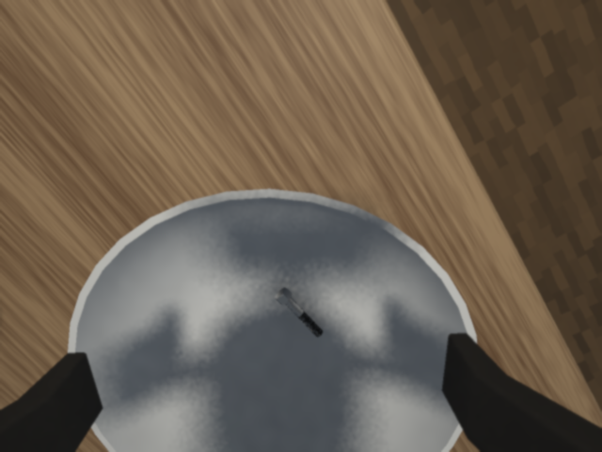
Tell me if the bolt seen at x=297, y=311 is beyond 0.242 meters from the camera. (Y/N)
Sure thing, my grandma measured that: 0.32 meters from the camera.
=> Y.
